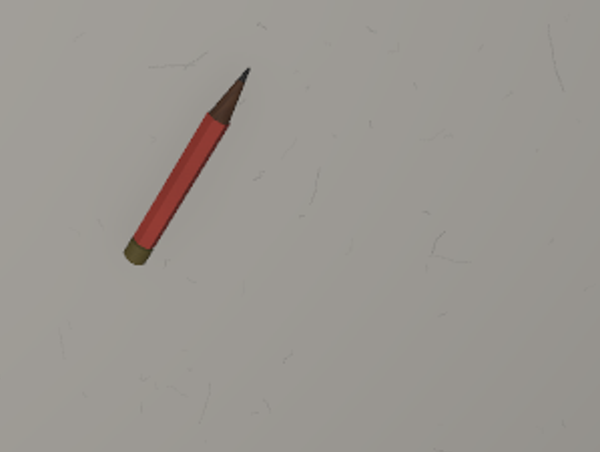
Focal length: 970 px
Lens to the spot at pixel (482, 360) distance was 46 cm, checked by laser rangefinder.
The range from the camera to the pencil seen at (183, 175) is 38.8 cm.
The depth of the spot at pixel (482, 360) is 46 cm.
